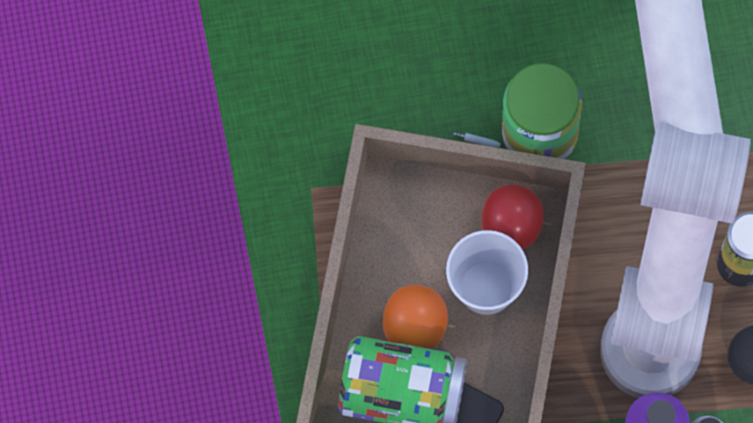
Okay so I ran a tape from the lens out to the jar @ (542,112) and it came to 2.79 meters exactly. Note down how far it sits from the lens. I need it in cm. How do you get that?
Depth ≈ 279.0 cm (given)
Answer: 279.0 cm
